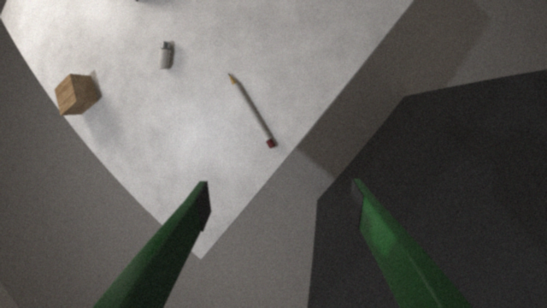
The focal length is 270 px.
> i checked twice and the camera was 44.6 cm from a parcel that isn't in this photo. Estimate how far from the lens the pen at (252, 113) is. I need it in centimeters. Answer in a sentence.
The camera sees the pen at (252, 113) at a depth of 39.2 centimeters.
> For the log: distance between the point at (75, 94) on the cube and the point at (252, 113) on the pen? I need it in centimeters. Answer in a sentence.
The straight-line distance between the point at (75, 94) on the cube and the point at (252, 113) on the pen is 32.7 centimeters.
